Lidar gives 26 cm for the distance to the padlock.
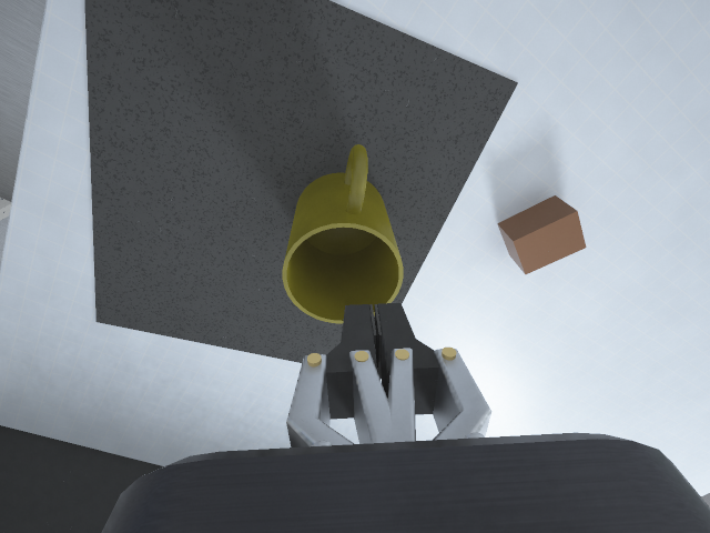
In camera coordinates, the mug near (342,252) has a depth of 34.6 cm.
